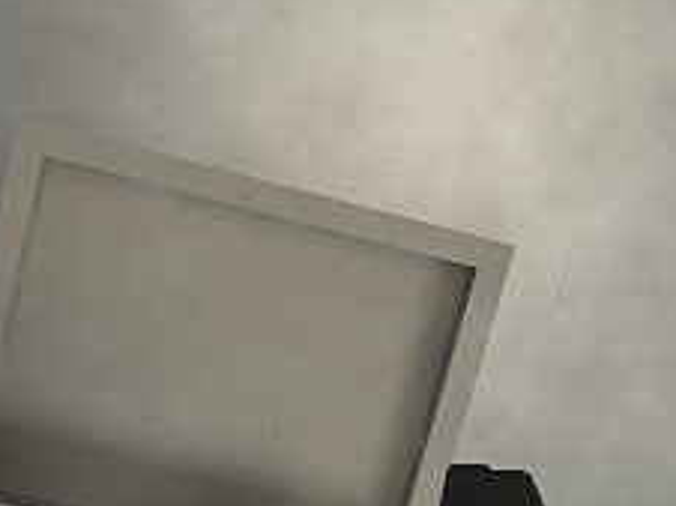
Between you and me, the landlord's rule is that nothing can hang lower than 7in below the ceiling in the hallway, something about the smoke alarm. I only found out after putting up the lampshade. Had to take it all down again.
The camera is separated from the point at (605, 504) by 10.1in.
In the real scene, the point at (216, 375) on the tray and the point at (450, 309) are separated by 2.5in, point to point.
